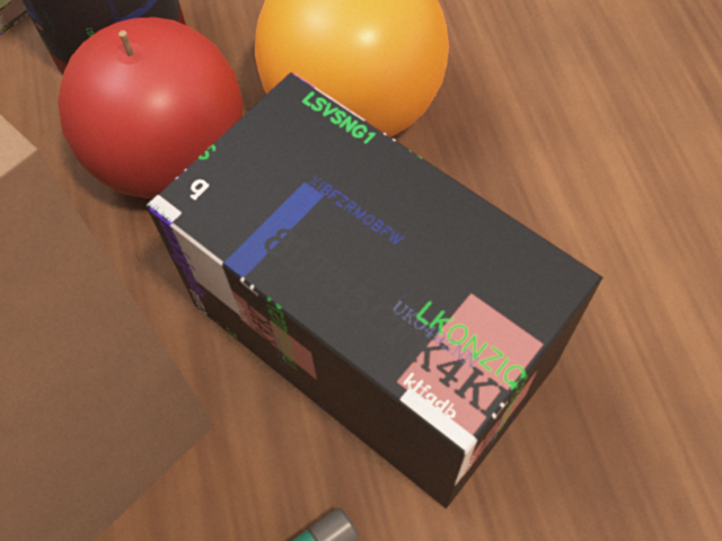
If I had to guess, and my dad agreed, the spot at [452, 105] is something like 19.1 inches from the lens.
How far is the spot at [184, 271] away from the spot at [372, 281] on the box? 3 inches
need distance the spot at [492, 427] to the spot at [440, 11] 6.4 inches
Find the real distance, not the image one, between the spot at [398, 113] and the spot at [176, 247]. 3.9 inches
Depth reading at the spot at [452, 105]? 14 inches
